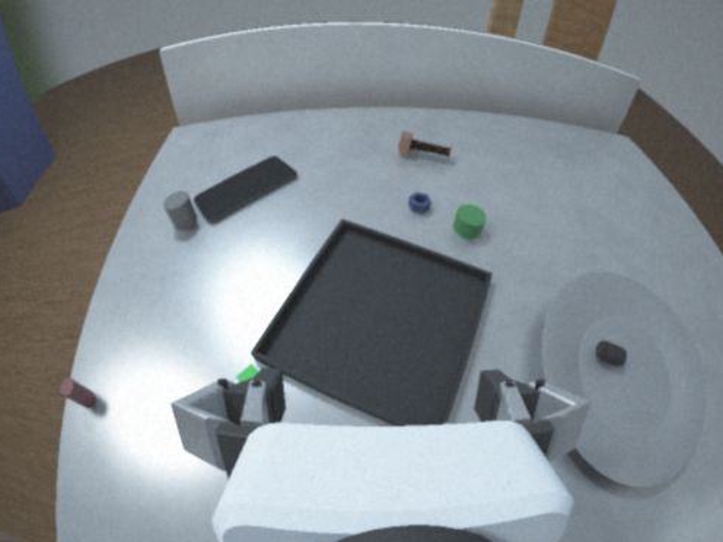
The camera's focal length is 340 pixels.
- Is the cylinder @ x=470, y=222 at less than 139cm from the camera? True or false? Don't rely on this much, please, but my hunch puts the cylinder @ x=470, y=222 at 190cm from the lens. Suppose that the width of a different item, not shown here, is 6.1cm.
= true
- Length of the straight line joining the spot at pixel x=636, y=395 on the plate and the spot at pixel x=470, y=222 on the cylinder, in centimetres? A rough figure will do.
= 29
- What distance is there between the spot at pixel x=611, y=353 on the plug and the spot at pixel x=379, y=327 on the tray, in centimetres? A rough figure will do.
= 25
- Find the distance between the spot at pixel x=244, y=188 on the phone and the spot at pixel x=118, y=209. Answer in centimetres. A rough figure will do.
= 137
